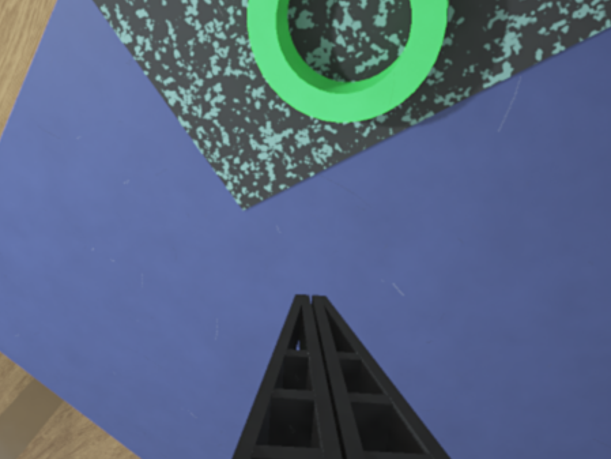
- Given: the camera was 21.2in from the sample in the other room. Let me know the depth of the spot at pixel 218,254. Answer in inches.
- about 16.8in
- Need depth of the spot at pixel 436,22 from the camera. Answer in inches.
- about 10.6in
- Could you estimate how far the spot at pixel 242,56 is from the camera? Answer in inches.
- about 12.9in
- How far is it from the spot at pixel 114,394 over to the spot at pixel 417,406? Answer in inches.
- about 14.5in
